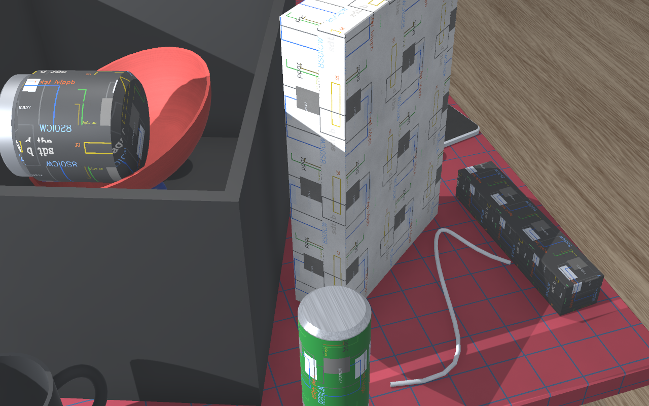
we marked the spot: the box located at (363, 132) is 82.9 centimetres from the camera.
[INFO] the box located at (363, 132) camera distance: 82.9 centimetres
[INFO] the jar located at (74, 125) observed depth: 78.6 centimetres
